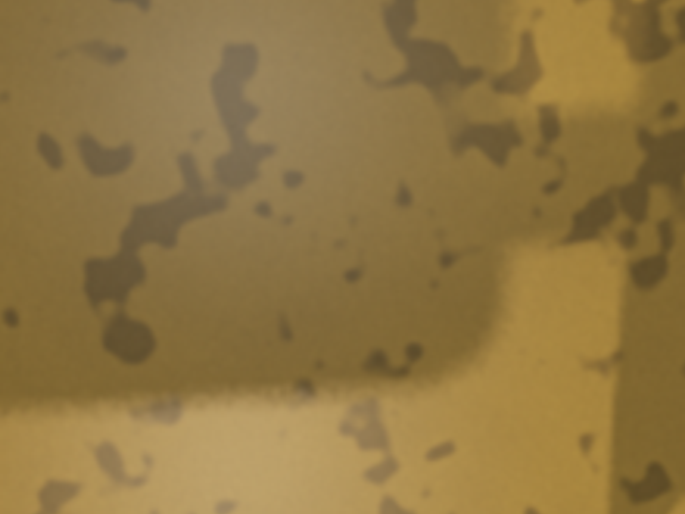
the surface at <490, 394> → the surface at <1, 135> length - 7 centimetres
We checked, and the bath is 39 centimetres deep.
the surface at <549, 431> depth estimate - 15.6 centimetres
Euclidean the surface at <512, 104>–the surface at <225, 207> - 3.8 centimetres
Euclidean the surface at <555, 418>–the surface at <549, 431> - 0.2 centimetres
